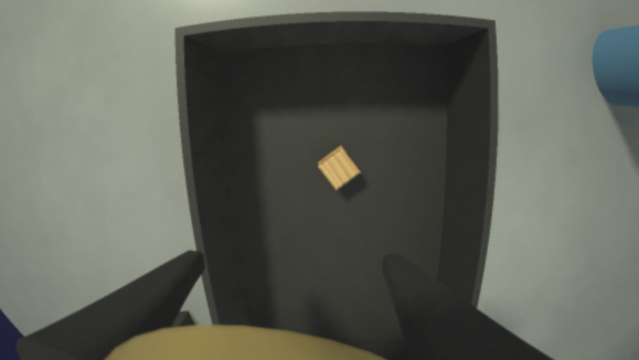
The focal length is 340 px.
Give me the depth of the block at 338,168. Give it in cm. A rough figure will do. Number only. 21
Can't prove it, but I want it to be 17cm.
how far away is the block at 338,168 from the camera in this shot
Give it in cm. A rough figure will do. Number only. 21
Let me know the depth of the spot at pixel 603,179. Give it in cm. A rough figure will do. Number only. 24
